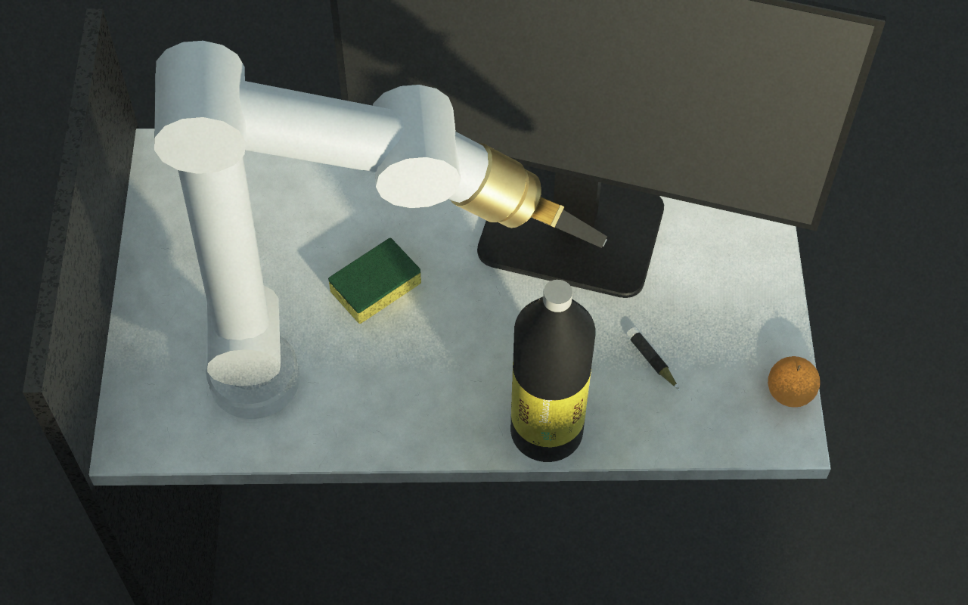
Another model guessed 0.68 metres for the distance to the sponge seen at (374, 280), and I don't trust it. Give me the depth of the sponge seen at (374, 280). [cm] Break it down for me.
Real size ~ 10.6 cm
Endpoints: (340, 303), (409, 257)
Apparent size = sqrt((409 - 340)**2 + (303 - 257)**2) = 83 px
Focal length ~ 1540 px
Depth = focal length * real size / apparent size = 1540 * 10.6 / 83 = 196.7 cm
